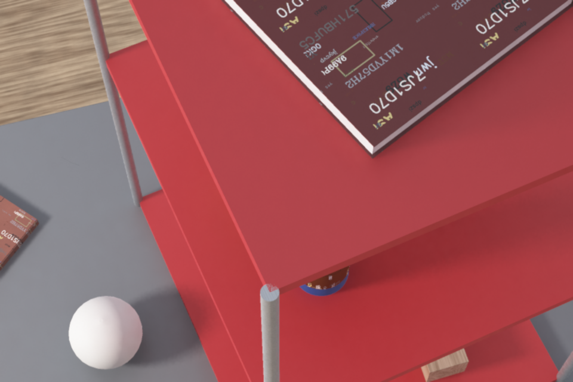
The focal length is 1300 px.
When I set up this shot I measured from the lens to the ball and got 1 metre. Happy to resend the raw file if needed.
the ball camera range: 1 metre
